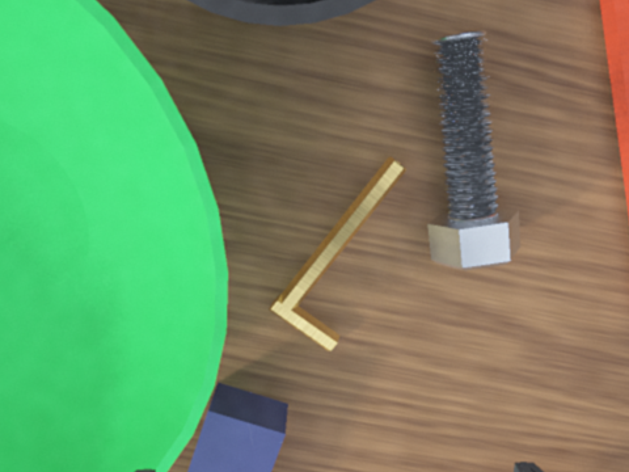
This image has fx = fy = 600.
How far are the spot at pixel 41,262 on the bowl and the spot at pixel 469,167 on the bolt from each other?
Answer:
5.6 inches
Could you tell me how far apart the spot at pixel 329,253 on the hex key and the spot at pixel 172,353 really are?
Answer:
2.3 inches
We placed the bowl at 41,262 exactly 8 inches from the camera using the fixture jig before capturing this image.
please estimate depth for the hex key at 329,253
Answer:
7.8 inches
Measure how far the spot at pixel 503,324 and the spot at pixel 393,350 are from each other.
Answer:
1.6 inches
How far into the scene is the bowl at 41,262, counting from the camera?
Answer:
8 inches
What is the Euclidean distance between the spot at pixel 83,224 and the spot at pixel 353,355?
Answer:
4.1 inches
